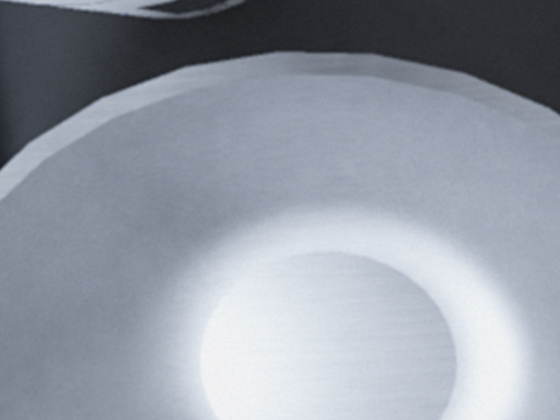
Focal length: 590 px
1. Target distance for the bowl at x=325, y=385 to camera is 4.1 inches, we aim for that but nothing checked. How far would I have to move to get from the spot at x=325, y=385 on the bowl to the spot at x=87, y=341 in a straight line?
2.3 inches
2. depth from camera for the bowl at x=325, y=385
5.8 inches
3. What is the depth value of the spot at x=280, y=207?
5.2 inches
